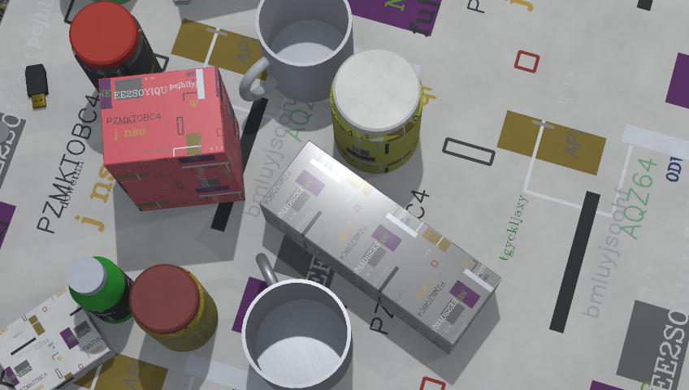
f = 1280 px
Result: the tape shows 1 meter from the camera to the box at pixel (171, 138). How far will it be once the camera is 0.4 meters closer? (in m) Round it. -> 0.6 meters
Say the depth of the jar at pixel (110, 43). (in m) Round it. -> 1.04 meters
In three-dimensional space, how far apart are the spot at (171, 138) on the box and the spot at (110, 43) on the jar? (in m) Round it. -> 0.11 meters
